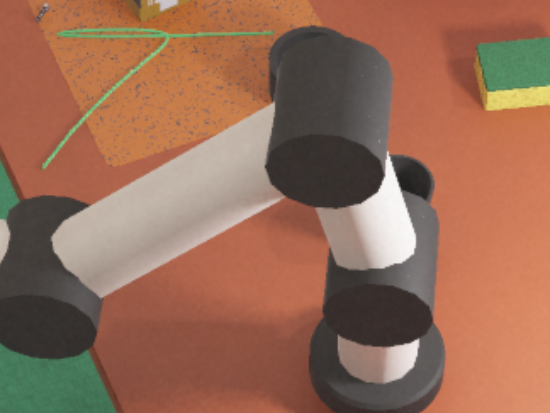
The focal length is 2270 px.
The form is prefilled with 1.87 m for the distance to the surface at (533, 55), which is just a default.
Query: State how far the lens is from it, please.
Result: Approximately 2.4 m.
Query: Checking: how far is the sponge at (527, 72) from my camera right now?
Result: I'd estimate 2.39 m.
